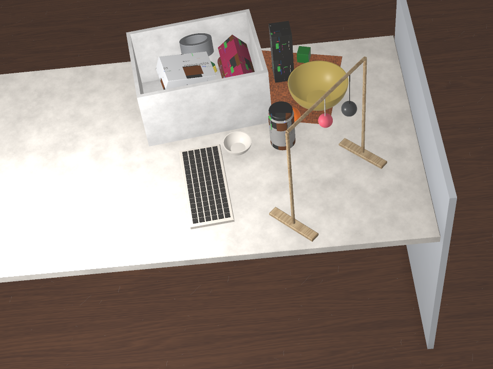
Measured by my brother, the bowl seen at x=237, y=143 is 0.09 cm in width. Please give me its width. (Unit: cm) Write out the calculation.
0.09 cm can't be right, so I'll go by the picture.
Distance ≈ 285.6 cm
Edges: (223, 143), (251, 143)
Apparent size = 251 - 223 = 28 px
Focal length ≈ 920 px
Real size = distance * apparent size / focal length = 285.6 * 28 / 920 = 8.7 cm
